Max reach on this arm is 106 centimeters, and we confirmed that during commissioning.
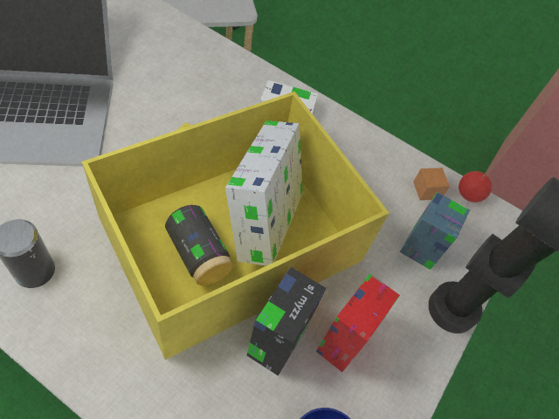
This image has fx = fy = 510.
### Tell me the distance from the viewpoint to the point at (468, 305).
Somewhere near 86 centimeters.

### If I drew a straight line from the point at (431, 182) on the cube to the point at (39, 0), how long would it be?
It comes to 87 centimeters.

